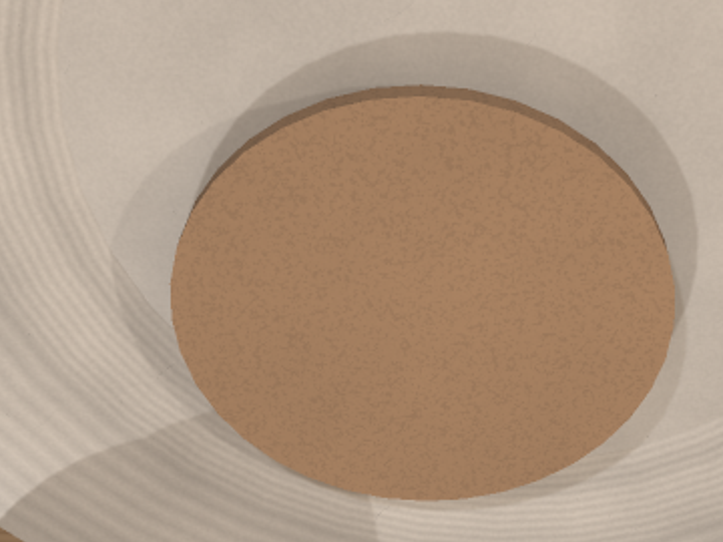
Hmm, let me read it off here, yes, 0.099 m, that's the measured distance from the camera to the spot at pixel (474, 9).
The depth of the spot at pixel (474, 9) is 0.099 m.
